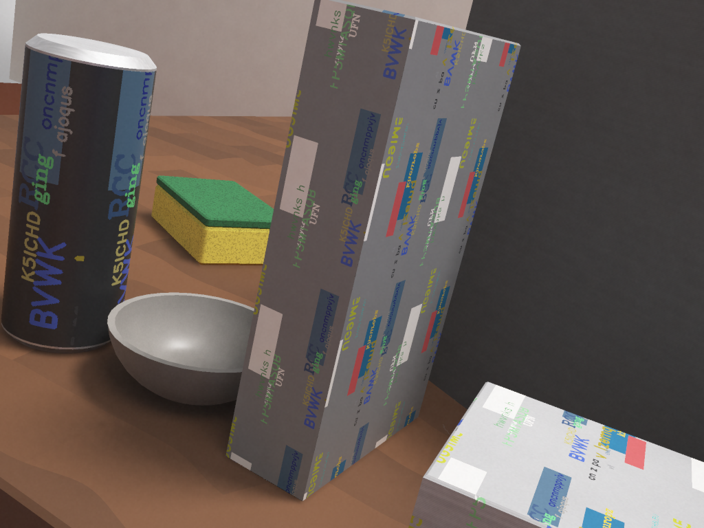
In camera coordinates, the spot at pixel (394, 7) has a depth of 3.805 m.
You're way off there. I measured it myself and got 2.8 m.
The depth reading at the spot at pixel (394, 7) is 2.8 m.
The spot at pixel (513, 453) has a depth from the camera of 0.158 m.
